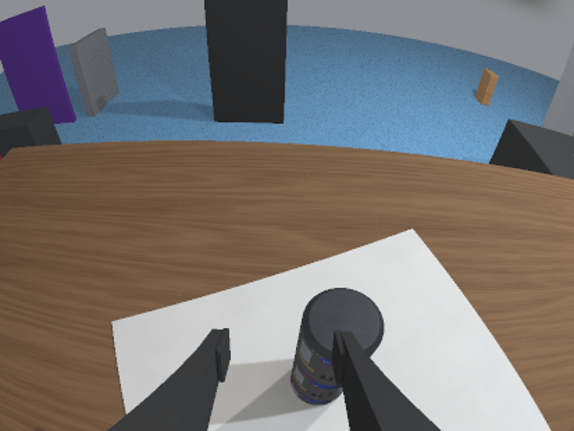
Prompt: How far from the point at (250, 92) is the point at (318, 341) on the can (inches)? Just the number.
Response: 72.8

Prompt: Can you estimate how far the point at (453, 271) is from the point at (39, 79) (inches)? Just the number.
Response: 103.6

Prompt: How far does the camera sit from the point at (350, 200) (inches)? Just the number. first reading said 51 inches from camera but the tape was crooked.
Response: 18.5

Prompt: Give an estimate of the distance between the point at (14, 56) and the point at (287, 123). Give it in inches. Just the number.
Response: 81

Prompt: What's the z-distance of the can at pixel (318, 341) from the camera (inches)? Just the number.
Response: 7.2

